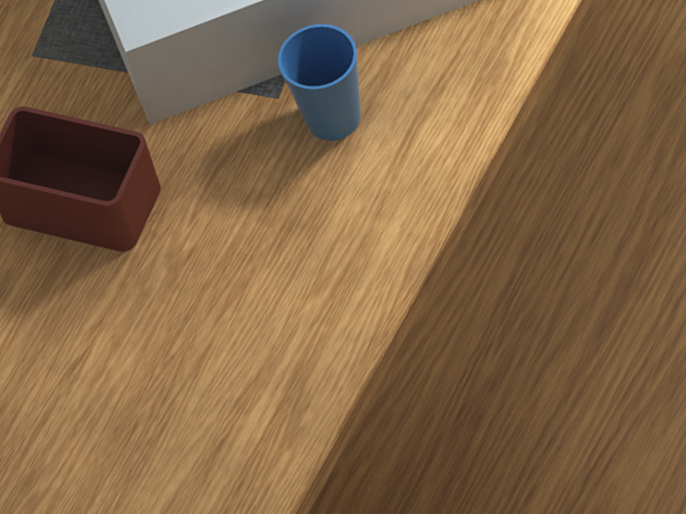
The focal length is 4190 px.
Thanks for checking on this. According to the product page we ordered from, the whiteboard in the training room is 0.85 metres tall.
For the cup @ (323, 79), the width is 0.07 metres.
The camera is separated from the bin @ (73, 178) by 4 metres.
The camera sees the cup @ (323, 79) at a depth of 3.97 metres.
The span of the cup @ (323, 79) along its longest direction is 0.11 metres.
